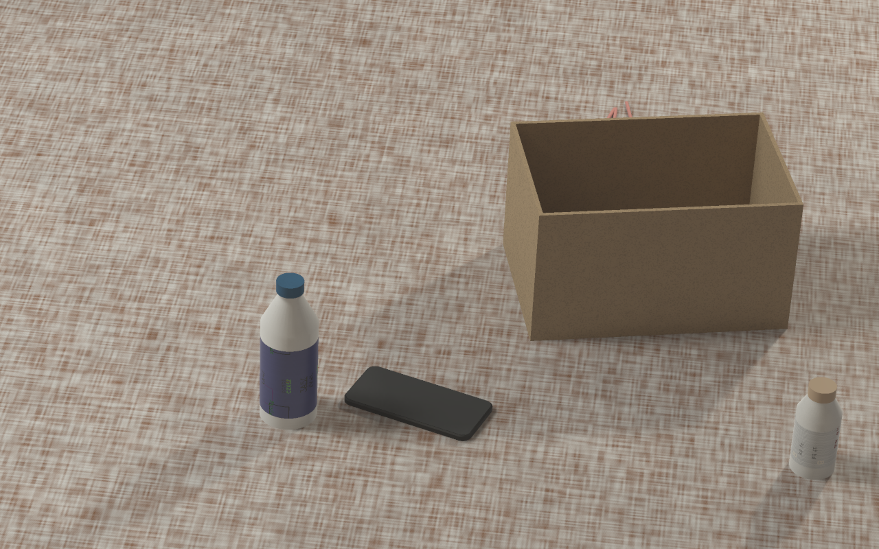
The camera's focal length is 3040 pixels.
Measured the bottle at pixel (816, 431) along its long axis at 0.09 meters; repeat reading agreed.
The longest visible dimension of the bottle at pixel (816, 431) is 0.09 meters.
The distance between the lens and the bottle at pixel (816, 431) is 2.51 meters.
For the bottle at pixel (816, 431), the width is 0.04 meters.
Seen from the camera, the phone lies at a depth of 2.59 meters.
